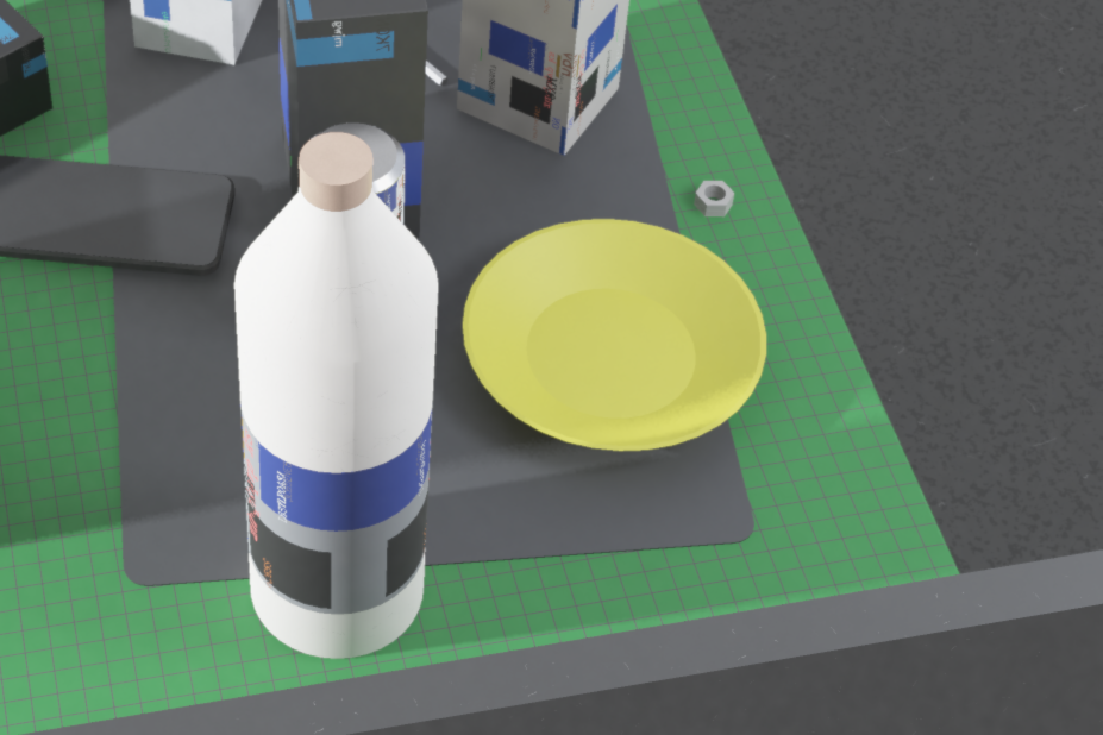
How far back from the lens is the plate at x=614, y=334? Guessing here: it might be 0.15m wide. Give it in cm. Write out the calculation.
Real span ≈ 16.2 cm
Edge pixels: (464, 319), (765, 350)
Span in pixels = √((765 − 464)² + (350 − 319)²) = 303 px
Focal length ≈ 2300 px
Depth = focal length × real span / span in pixels = 2300 × 16.2 / 303 = 123.0 cm
